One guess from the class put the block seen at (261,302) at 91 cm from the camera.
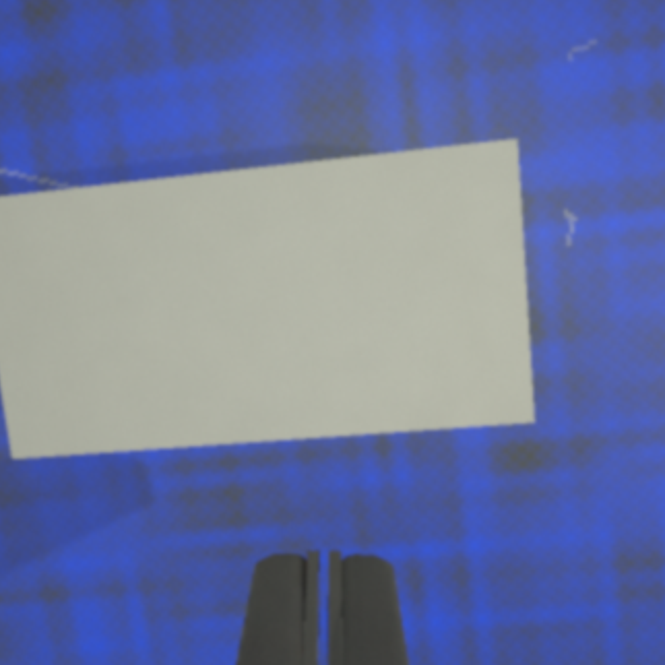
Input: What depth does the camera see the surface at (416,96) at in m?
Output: 0.121m or so.
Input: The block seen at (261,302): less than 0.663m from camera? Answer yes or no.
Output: Yes.
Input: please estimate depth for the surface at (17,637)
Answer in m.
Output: The camera is 0.139m from the surface at (17,637).
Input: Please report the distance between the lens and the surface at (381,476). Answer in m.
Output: I'd estimate 0.128m.
